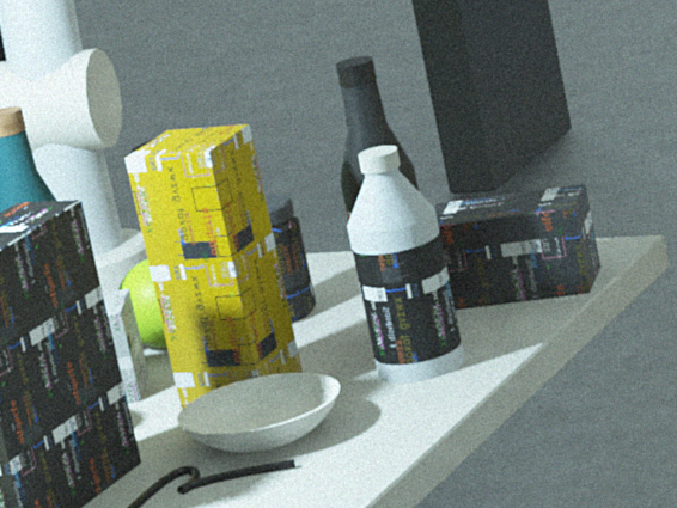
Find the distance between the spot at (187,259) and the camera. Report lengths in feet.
9.1 feet
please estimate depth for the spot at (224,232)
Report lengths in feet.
9 feet
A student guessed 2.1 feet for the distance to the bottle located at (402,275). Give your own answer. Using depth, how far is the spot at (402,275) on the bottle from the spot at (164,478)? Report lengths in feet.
0.8 feet
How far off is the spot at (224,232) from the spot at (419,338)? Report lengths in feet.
0.6 feet
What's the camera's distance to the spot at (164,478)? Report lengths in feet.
8.7 feet
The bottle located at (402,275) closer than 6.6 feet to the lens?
nope
